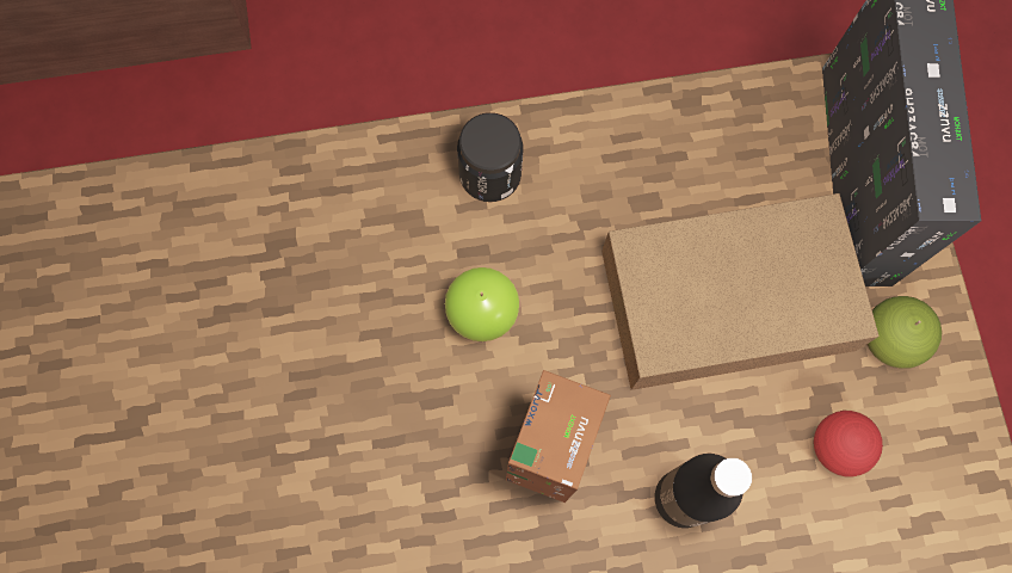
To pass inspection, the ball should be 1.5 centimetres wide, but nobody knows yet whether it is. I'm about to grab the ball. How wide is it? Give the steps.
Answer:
Depth ≈ 105.2 cm
Endpoints: (814, 444), (882, 444)
Apparent size = 882 − 814 = 68 px
Focal length ≈ 1060 px
Real size = depth × apparent size ÷ focal length = 105.2 × 68 ÷ 1060 = 6.7 cm
